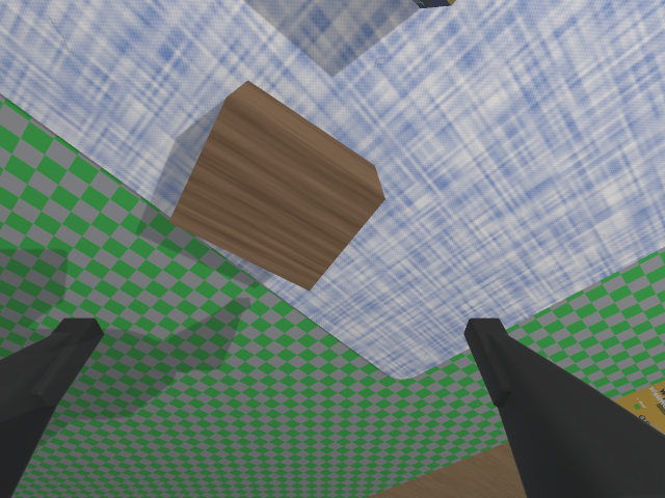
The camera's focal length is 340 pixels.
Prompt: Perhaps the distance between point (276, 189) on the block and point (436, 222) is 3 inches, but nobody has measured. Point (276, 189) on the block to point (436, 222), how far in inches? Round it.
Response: approx. 4 inches

